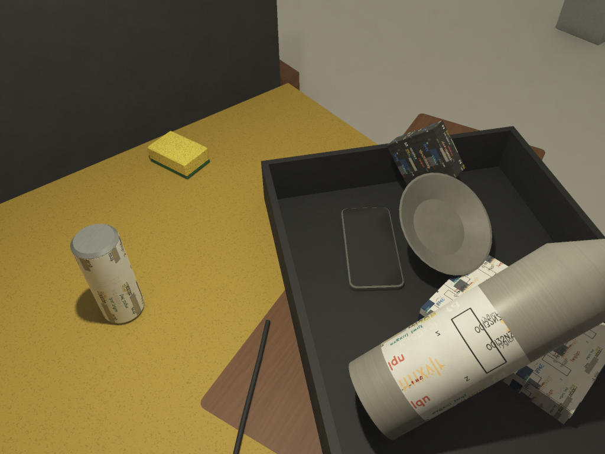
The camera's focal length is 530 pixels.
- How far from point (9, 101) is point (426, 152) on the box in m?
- 0.619 m.
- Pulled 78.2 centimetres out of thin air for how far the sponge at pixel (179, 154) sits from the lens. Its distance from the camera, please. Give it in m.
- 0.858 m.
